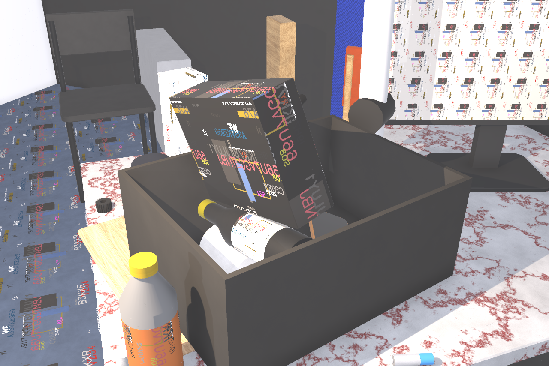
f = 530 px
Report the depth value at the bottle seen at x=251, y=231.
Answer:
In camera coordinates, the bottle seen at x=251, y=231 has a depth of 69.3 cm.
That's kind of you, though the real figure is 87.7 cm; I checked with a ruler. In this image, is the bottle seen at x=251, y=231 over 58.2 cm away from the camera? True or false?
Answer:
True
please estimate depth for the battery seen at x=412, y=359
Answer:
The camera is separated from the battery seen at x=412, y=359 by 83.6 cm.
